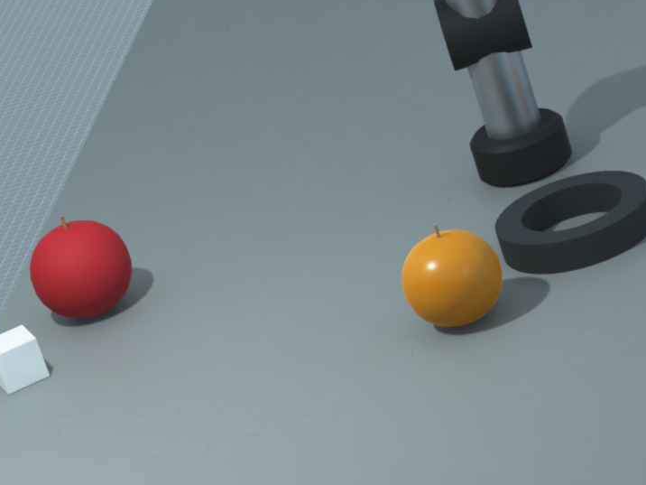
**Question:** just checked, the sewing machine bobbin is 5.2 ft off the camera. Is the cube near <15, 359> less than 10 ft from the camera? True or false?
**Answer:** True.

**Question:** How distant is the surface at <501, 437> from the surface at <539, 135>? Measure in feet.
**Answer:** 1.4 ft.

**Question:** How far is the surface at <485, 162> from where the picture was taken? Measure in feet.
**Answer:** 8.6 ft.

